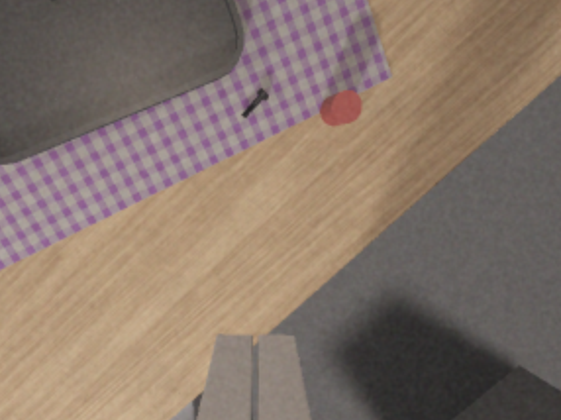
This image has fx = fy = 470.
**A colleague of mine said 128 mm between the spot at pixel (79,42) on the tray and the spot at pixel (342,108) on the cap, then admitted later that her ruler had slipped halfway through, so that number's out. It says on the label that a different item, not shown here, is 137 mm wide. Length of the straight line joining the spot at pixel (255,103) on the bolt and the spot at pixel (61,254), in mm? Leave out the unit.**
192

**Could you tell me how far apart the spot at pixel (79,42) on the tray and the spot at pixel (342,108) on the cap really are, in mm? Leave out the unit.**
192

